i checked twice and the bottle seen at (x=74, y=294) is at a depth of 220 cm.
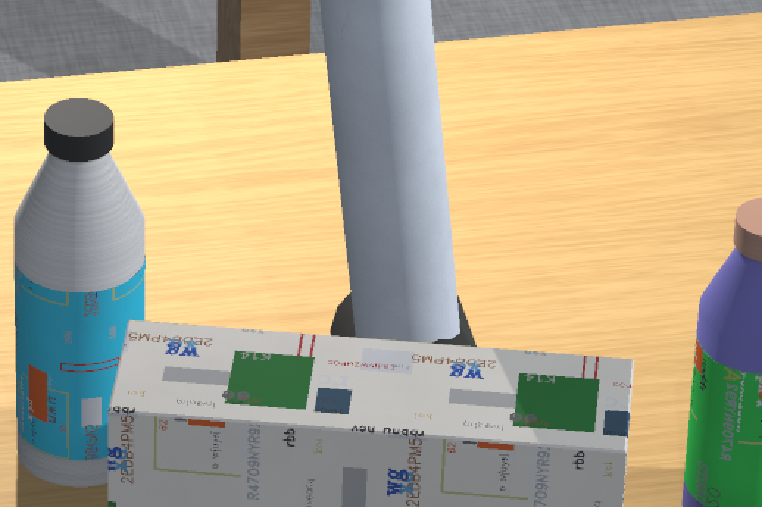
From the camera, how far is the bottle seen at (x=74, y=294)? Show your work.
Distance = 220.0 cm (your figure)
Answer: 220.0 cm
